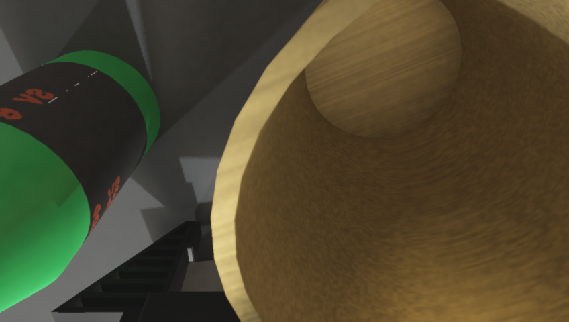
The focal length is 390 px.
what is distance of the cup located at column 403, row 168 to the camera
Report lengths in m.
Maybe 0.125 m.

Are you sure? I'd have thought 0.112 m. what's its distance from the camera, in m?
Roughly 0.125 m.

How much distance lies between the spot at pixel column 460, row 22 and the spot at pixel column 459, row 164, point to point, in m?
I'd say 0.043 m.

